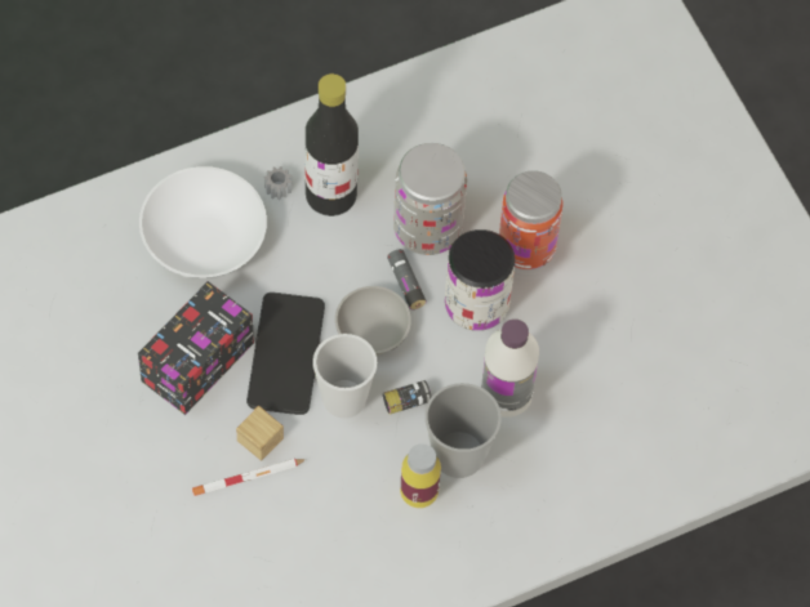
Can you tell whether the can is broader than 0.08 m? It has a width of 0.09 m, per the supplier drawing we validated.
Yes

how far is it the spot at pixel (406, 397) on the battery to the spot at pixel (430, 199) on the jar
I get 0.27 m.

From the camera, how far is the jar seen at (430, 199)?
That's 3.94 m.

